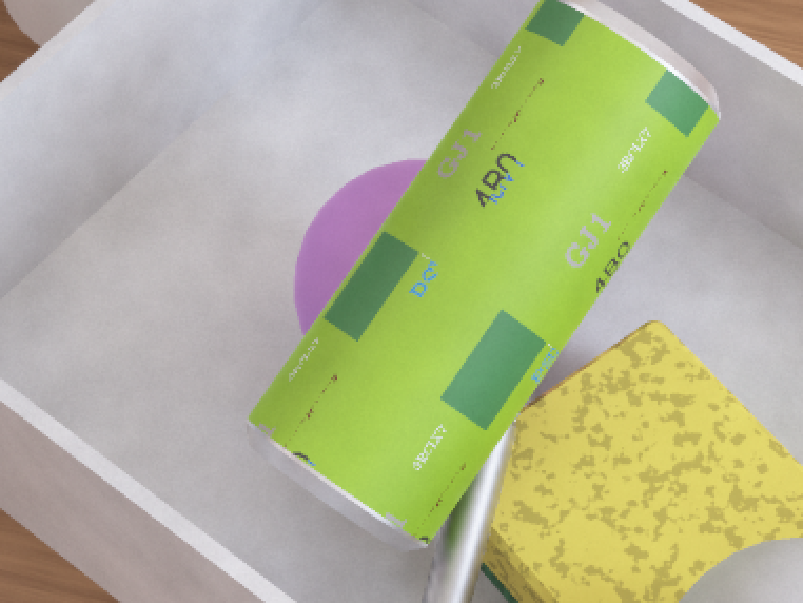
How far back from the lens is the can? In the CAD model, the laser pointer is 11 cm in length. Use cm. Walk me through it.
Real span ≈ 13.3 cm
Edge pixels: (323, 501), (649, 35)
Apparent span = sqrt((649 - 323)^2 + (501 - 35)^2) = 569 px
Focal length ≈ 2800 px
Depth = focal length * real span / apparent span = 2800 * 13.3 / 569 = 65.4 cm
